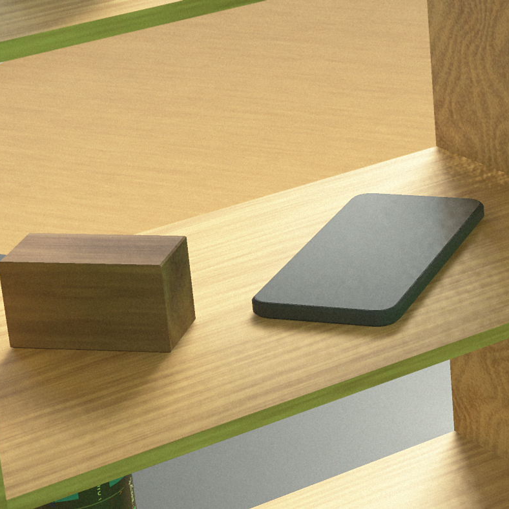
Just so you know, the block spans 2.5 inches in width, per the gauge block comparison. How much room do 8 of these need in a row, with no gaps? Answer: 20 inches.
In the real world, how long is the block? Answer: 4 inches.
